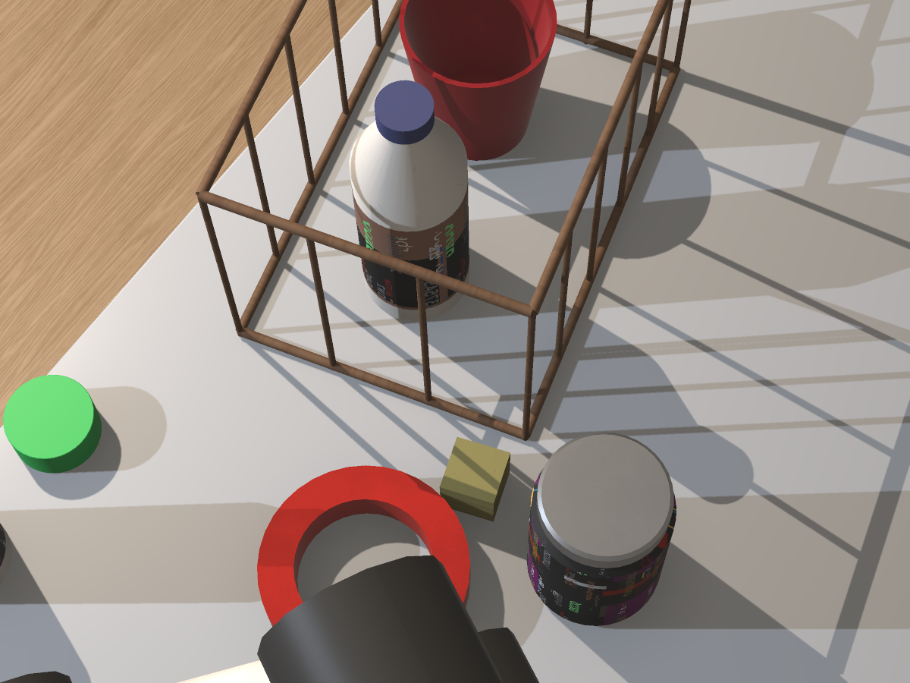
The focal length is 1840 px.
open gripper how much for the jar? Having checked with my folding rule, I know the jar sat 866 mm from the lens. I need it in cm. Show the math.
Distance from the camera = 86.6 cm (from the question)
Opposite edges: (530, 524), (672, 534)
Apparent span = √((672 − 530)² + (534 − 524)²) = 142 px
Physical span = distance from the camera × apparent span ÷ focal length = 86.6 × 142 ÷ 1840 = 6.7 cm
